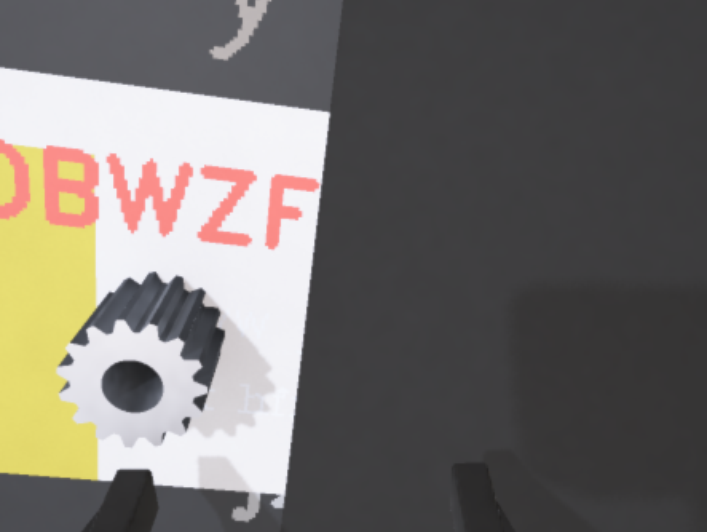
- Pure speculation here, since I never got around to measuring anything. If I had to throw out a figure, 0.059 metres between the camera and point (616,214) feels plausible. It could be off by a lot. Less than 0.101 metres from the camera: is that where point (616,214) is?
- no
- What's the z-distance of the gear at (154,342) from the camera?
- 0.112 metres
